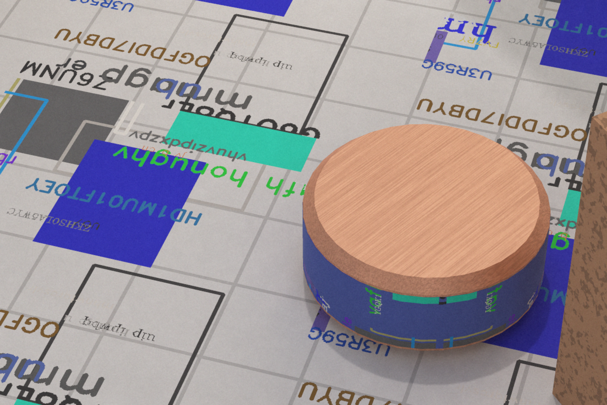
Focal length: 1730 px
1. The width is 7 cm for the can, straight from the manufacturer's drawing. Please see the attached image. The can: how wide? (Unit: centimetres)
7 centimeters
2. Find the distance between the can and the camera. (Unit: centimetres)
48.8 centimeters
